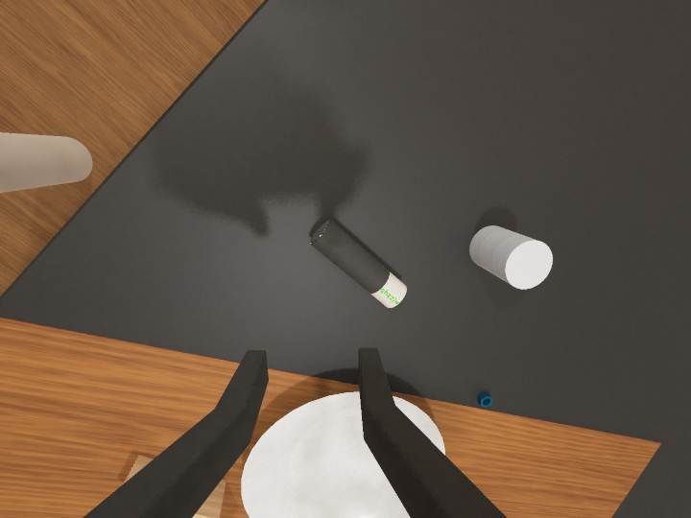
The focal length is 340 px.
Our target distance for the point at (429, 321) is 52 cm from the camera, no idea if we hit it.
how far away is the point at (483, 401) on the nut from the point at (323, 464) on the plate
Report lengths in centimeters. 13.1
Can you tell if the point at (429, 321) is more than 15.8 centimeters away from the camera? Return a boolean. true
